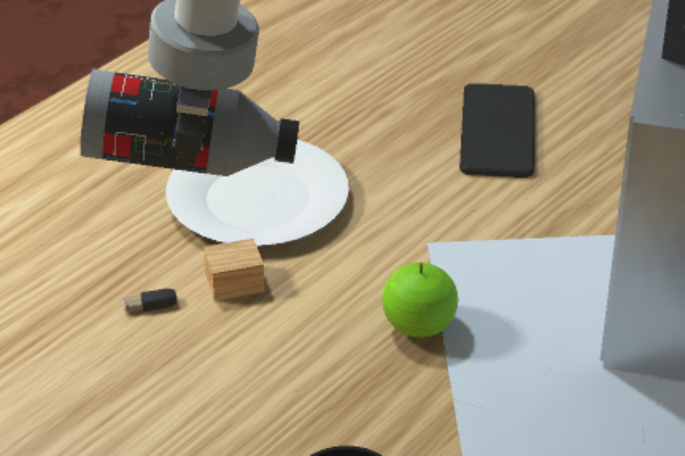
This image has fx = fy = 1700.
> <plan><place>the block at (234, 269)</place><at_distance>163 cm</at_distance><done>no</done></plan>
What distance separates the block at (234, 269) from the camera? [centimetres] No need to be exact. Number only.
143
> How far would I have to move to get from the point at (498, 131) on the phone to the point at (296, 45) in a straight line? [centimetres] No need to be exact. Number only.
25
